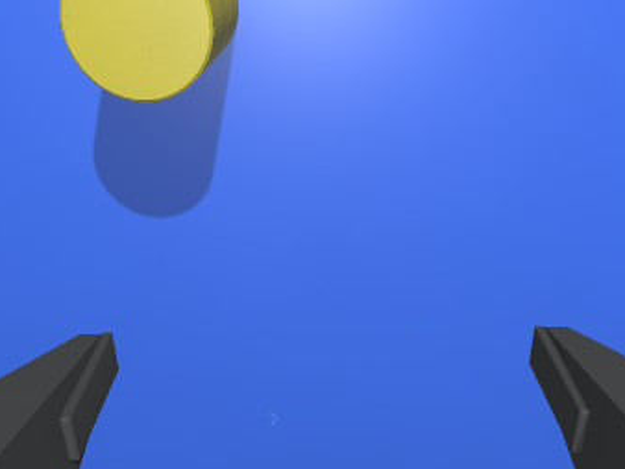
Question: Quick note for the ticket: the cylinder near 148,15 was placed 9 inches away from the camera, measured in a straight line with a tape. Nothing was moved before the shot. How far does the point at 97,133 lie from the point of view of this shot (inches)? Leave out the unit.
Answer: 12.3

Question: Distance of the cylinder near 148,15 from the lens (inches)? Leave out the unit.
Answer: 9

